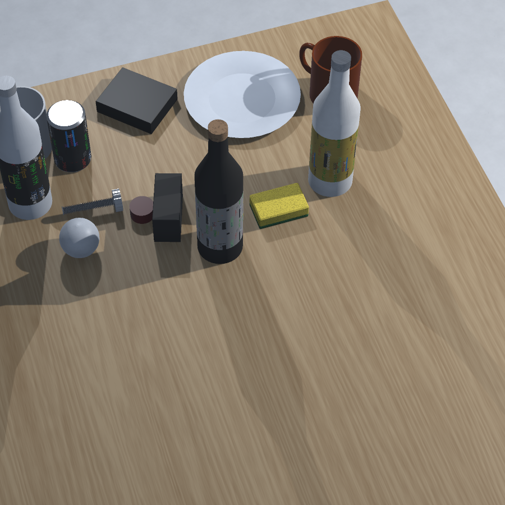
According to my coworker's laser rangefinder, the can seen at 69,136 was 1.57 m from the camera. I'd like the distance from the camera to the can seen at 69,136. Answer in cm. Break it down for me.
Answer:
Depth ≈ 157.0 cm, as given
No estimate is needed, so the answer is 157.0 cm.
